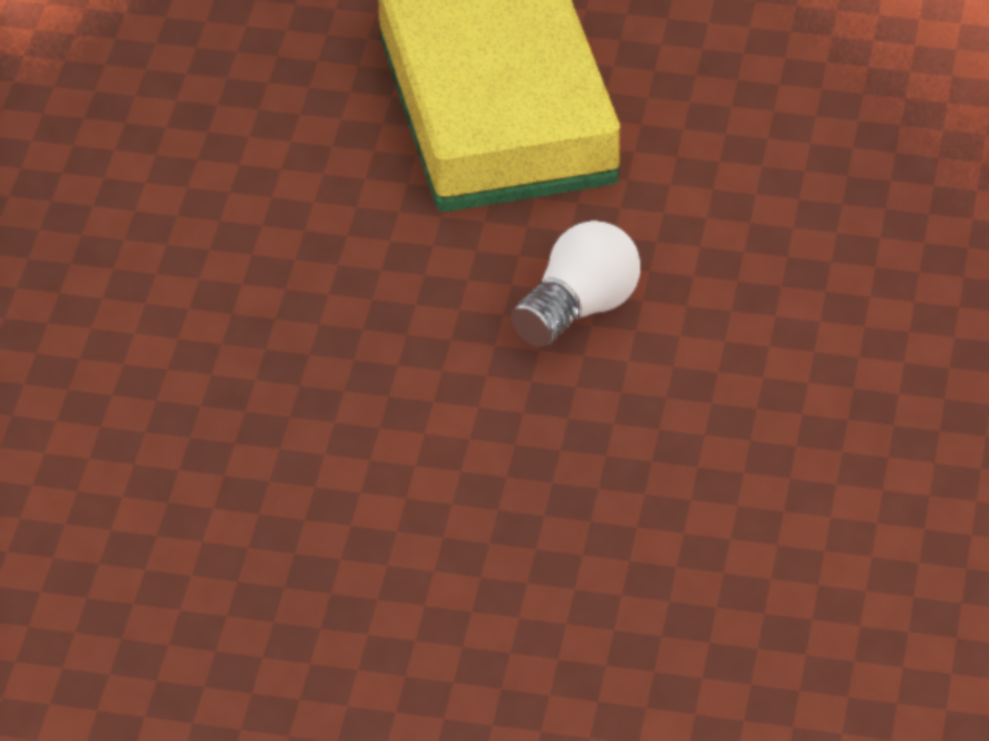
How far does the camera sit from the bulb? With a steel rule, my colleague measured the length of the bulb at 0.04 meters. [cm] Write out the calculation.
True span ≈ 4.0 cm (from the question)
Opposite edges: (543, 346), (619, 228)
Span in pixels = √((619 - 543)² + (346 - 228)²) = 140 px
Focal length ≈ 4140 px
Depth = focal length × true span / span in pixels = 4140 × 4.0 / 140 = 118.3 cm
